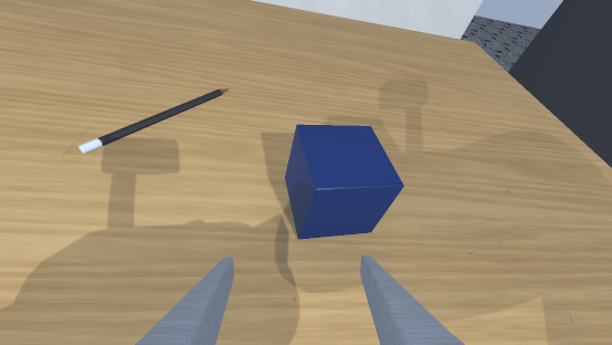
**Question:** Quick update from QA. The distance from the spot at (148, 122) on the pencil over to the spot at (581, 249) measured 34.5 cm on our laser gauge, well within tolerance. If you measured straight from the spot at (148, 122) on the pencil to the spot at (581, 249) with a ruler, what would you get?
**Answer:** 34.5 cm

